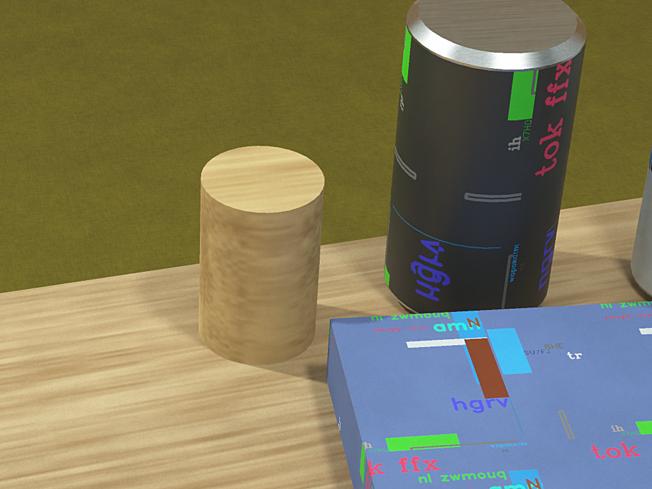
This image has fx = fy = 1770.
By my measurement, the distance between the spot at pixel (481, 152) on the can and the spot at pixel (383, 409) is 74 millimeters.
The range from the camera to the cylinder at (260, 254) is 454 millimeters.
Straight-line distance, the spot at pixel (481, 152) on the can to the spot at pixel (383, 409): 74 millimeters.
